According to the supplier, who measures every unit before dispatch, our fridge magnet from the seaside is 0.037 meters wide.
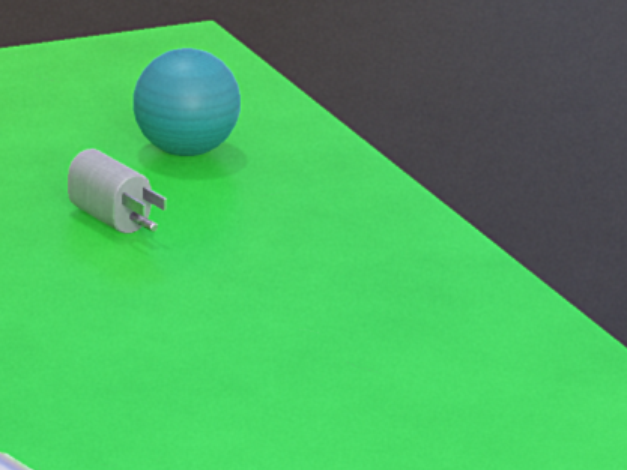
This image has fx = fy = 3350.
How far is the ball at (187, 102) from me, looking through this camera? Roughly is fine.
About 1.7 meters from the camera.
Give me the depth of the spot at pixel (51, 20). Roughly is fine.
Roughly 3.9 meters.
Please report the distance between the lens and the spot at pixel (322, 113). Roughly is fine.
I'd estimate 1.8 meters.
